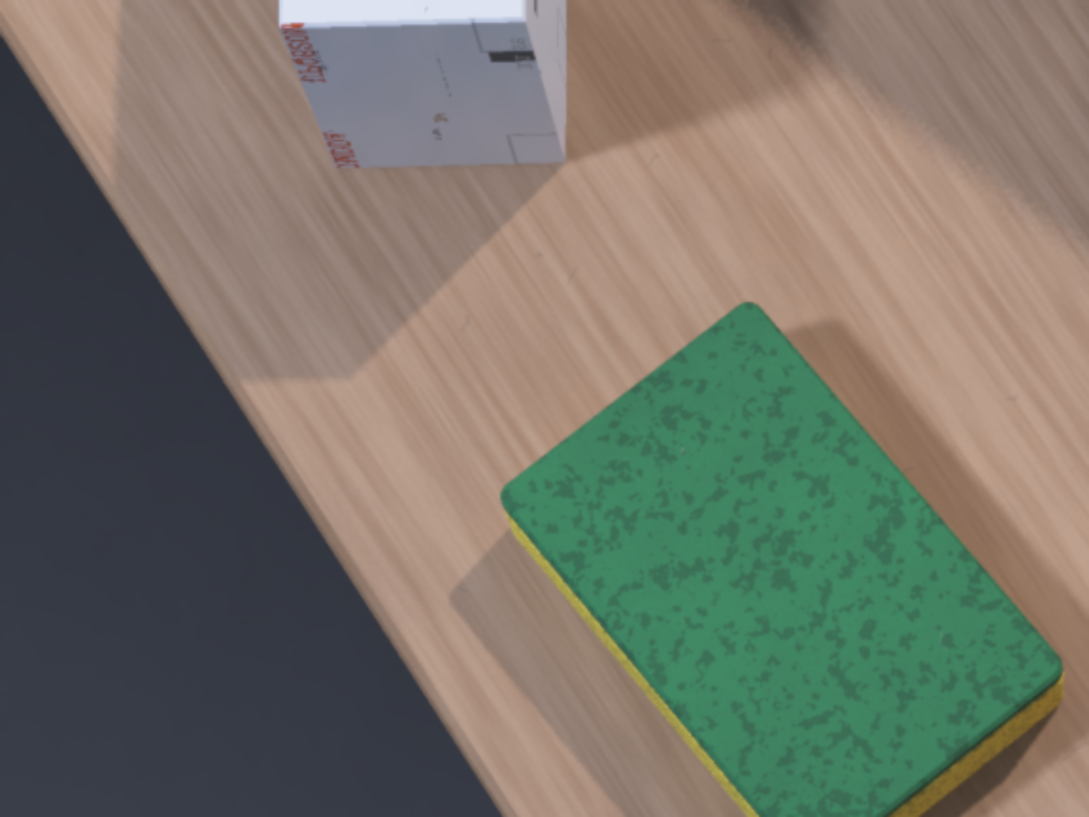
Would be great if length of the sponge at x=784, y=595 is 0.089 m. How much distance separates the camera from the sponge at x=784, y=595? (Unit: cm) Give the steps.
True span ≈ 11.6 cm
Endpoints: (621, 396), (949, 791)
Span in the image = √((949 − 621)² + (791 − 396)²) = 513 px
Focal length ≈ 5140 px
Distance from the camera = focal length × true span ÷ span in the image = 5140 × 11.6 ÷ 513 = 116.2 cm
